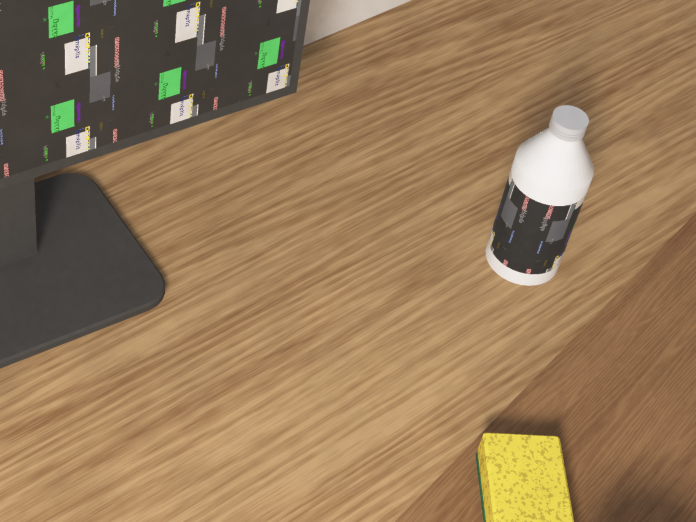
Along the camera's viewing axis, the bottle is 1.13 meters out.
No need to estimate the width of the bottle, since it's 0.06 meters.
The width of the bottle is 0.06 meters.
